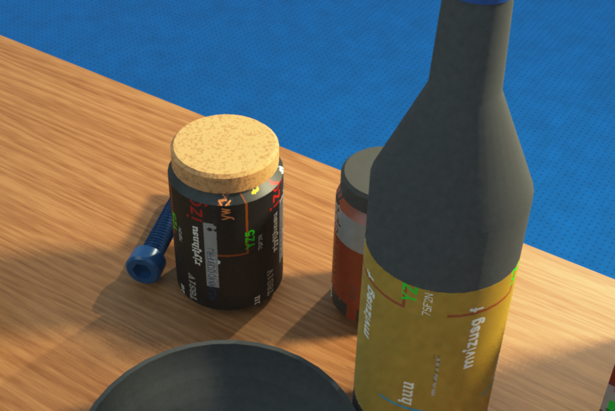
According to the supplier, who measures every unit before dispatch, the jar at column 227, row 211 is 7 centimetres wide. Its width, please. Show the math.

Actual span = 7.0 cm (as stated)
No estimate is needed, so the answer is 7.0 cm.
